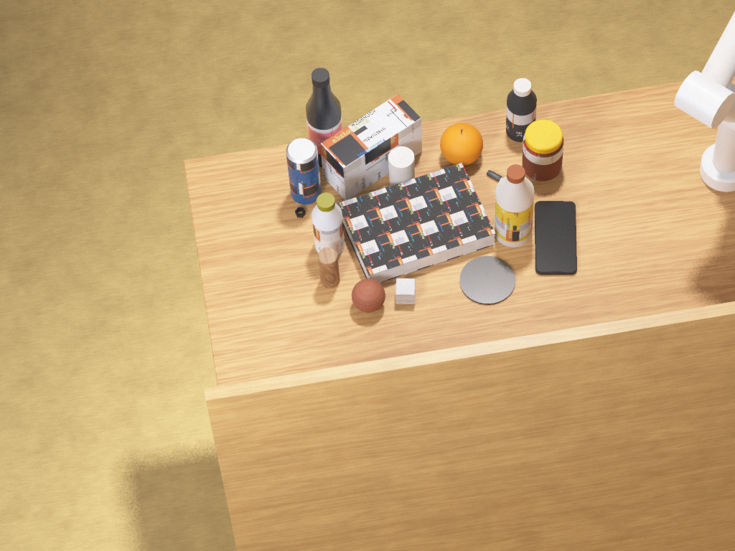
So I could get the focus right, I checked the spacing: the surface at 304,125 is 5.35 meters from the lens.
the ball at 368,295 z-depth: 4.01 meters.
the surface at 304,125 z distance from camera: 5.35 meters.
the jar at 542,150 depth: 4.11 meters.
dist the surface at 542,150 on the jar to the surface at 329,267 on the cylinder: 0.47 meters.
